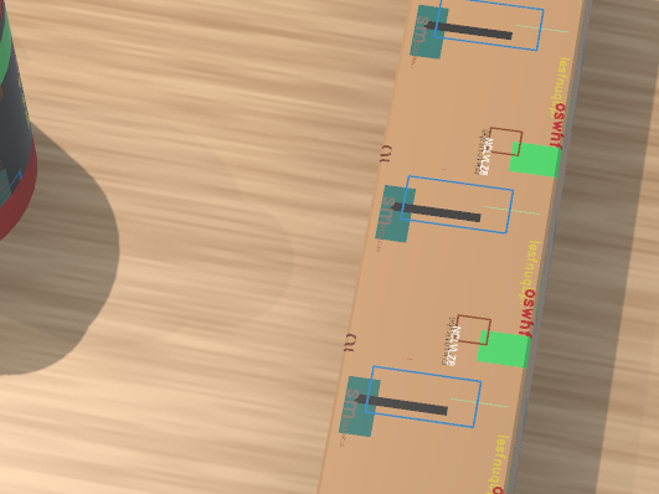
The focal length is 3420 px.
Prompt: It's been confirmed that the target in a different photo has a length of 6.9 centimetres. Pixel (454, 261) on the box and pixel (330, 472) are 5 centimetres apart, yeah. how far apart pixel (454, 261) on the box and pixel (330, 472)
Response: I get 5 centimetres.

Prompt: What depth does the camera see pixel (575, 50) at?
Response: The depth is 67.7 centimetres.

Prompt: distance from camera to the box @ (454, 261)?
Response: It's 65.6 centimetres away.

